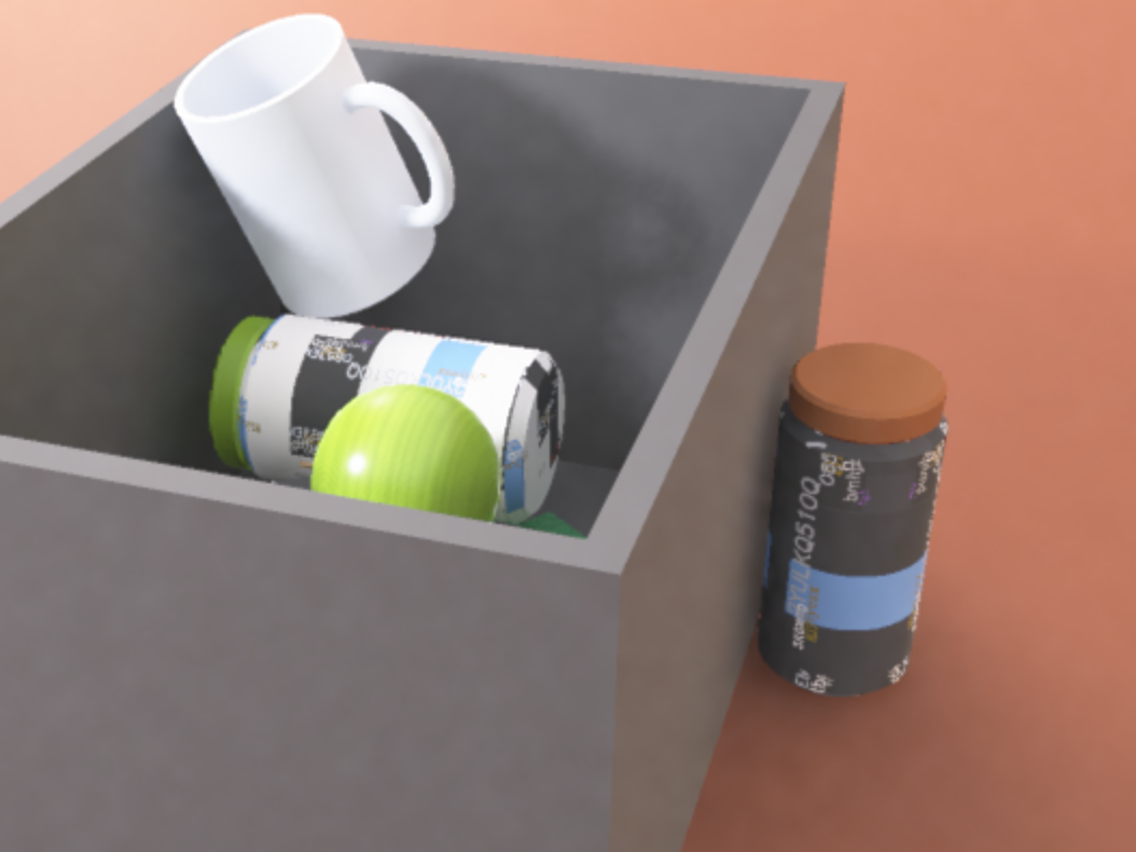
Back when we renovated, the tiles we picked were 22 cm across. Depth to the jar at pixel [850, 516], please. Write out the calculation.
Real span: about 6.5 cm
Edge pixels: (772, 506), (929, 532)
Span in the image = sqrt((929 - 772)^2 + (532 - 506)^2) = 159 px
Focal length: about 1690 px
Distance from the camera = focal length * real span / span in the image = 1690 * 6.5 / 159 = 69.1 cm
